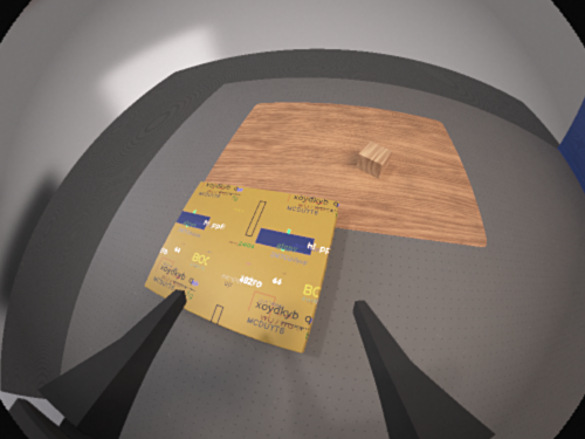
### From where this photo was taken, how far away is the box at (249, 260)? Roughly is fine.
approximately 20 cm

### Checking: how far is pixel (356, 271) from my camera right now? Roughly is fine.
approximately 22 cm

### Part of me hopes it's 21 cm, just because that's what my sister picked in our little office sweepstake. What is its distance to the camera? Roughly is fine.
approximately 22 cm

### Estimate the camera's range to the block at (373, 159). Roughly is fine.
approximately 27 cm

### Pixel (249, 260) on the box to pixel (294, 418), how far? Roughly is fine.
approximately 17 cm

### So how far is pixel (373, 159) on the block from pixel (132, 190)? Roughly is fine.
approximately 44 cm

